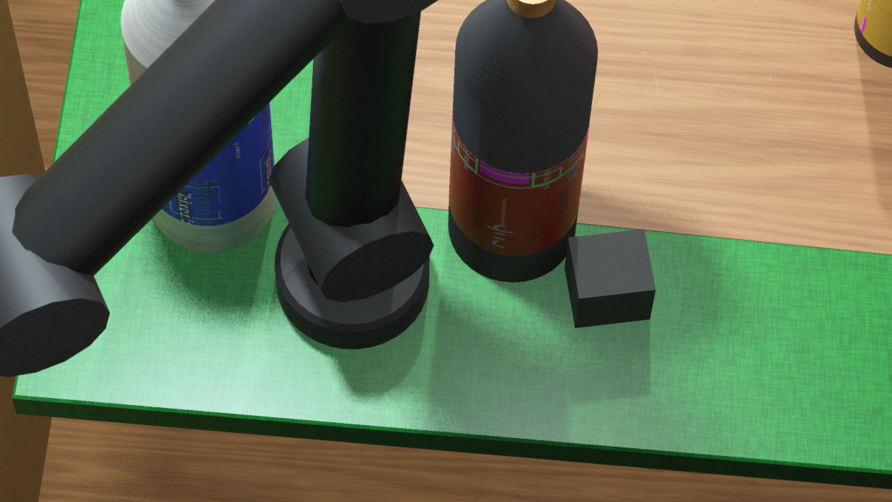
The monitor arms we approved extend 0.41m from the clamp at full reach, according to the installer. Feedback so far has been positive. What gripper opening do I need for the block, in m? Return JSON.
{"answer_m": 0.06}
